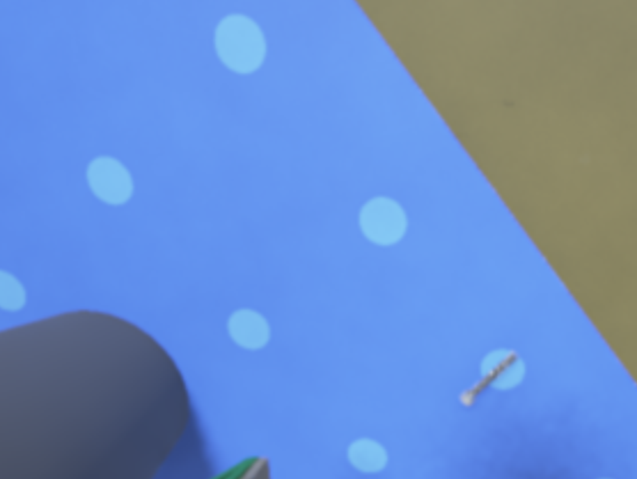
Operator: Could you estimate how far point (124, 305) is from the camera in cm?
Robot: Approximately 20.6 centimeters
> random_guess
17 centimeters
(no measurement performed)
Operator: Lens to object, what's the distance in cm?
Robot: Approximately 20.6 centimeters
